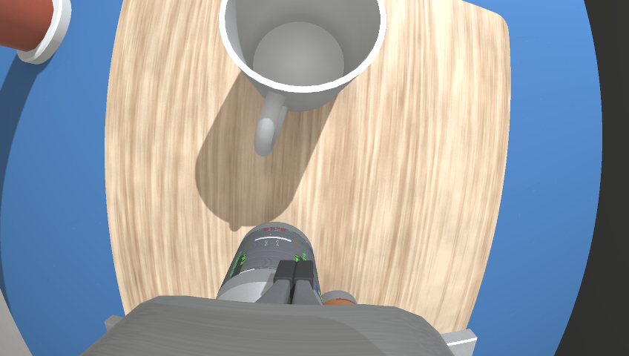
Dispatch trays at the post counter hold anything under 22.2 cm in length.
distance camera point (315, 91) 12.7 cm
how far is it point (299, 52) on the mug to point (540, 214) 33.1 cm
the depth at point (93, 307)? 24.7 cm
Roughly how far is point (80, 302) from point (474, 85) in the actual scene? 51.2 cm
